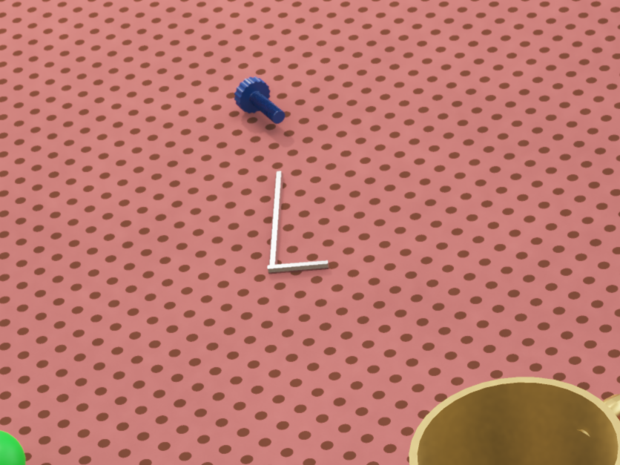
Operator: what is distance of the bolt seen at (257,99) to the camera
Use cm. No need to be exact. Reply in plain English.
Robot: The bolt seen at (257,99) is at a depth of 119 centimetres.
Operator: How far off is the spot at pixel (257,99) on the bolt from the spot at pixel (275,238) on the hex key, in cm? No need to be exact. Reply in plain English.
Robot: Measured in 3D, the distance from the spot at pixel (275,238) on the hex key to the spot at pixel (257,99) on the bolt is 11 centimetres.
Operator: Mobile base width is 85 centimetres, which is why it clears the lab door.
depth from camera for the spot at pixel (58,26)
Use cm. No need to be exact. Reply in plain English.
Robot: The depth of the spot at pixel (58,26) is 130 centimetres.
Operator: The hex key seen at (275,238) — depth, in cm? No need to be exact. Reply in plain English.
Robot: Along the camera's viewing axis, the hex key seen at (275,238) is 111 centimetres out.
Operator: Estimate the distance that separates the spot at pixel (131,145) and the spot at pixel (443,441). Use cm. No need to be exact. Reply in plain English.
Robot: Between the spot at pixel (131,145) and the spot at pixel (443,441), the distance is 40 centimetres.
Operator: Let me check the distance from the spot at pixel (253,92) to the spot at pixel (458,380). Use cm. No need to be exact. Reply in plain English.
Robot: A string stretched from the spot at pixel (253,92) to the spot at pixel (458,380) would measure 25 centimetres.
